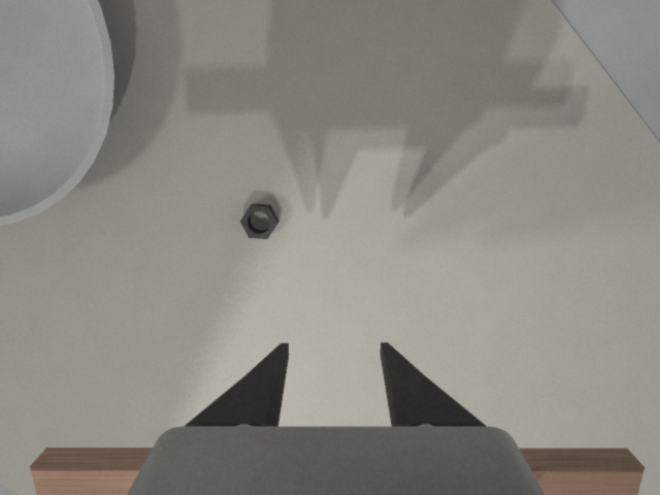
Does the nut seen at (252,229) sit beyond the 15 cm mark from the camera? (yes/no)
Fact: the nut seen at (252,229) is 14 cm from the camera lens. no
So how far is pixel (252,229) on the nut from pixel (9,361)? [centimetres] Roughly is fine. 11 cm
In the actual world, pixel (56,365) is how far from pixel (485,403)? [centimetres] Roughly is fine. 16 cm
